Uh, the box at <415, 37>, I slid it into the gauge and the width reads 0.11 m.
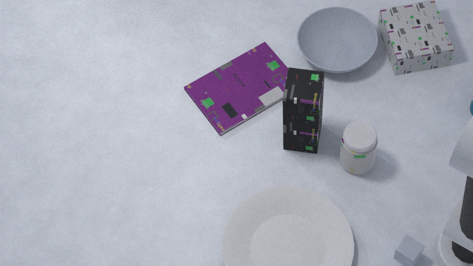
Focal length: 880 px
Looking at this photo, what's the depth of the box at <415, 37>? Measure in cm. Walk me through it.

Physical size ≈ 11.0 cm (your figure)
Opposite edges: (383, 42), (446, 31)
Size in pixels = √((446 − 383)² + (42 − 31)²) = 64 px
Distance = focal length × physical size ÷ size in pixels = 880 × 11.0 ÷ 64 = 151.2 cm
